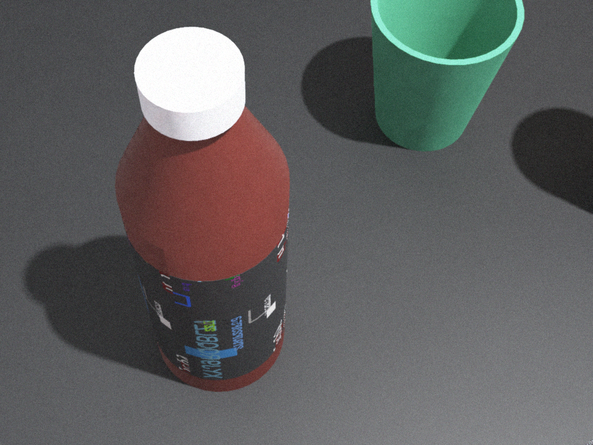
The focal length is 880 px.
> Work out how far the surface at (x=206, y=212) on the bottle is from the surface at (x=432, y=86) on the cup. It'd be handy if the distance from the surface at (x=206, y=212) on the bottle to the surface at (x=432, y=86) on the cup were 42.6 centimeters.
16.7 centimeters
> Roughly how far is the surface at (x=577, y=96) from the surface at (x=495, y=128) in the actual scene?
5.1 centimeters
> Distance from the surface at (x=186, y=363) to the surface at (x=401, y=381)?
9.6 centimeters
